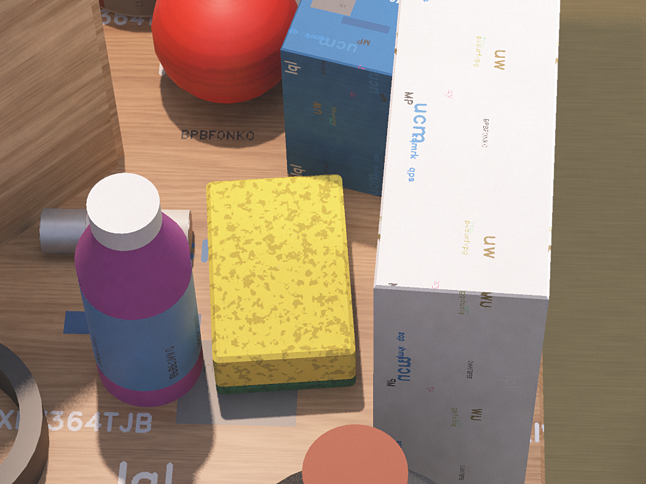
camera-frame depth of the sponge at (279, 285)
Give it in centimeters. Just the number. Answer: 96.9
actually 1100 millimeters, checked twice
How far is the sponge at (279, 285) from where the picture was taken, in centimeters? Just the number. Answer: 110
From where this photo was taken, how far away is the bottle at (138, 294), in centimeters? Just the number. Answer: 101.6
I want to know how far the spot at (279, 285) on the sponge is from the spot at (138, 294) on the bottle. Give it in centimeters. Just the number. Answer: 10.7
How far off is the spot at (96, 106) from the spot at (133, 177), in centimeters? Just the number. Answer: 14
